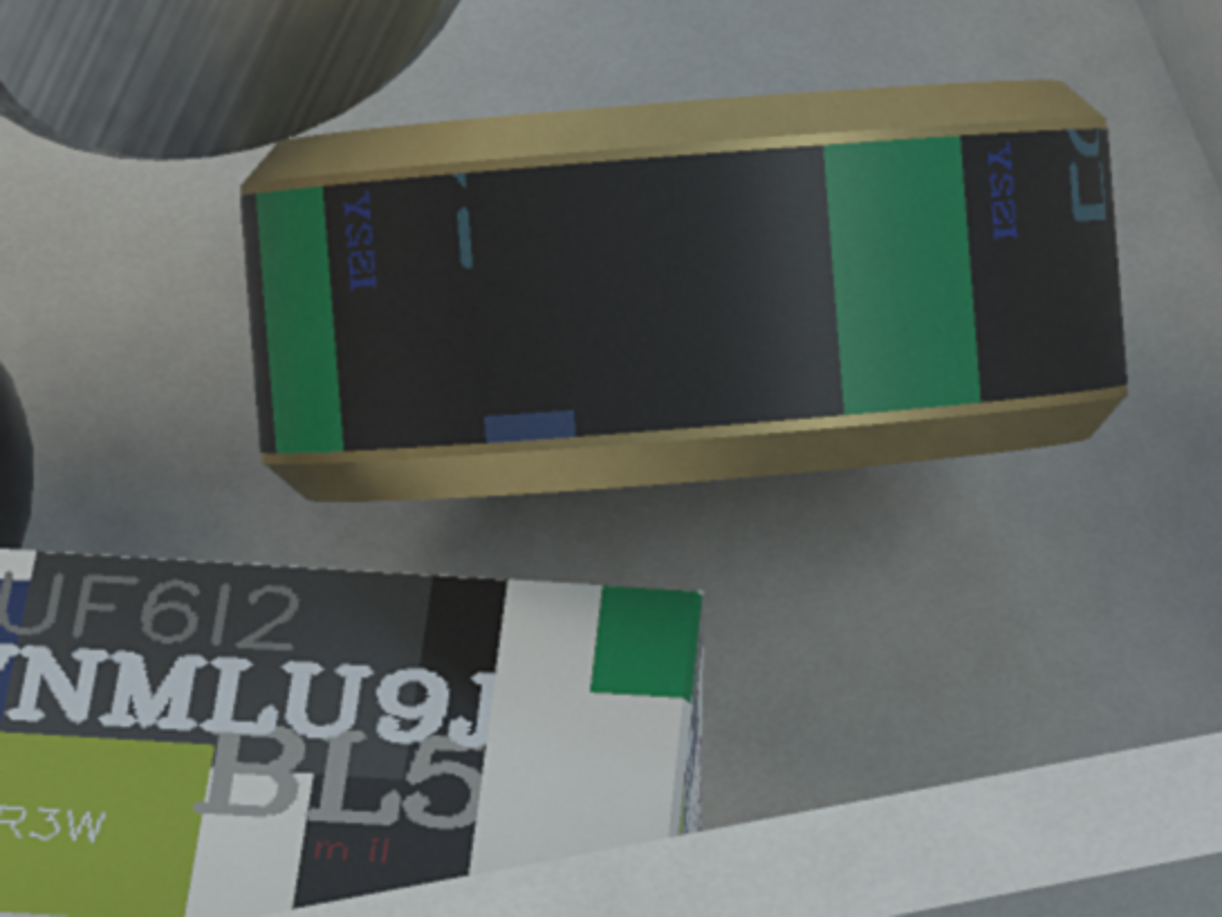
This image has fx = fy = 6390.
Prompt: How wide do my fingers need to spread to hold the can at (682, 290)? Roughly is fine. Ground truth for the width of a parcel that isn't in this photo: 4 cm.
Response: 3 cm

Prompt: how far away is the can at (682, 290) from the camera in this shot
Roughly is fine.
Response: 58 cm

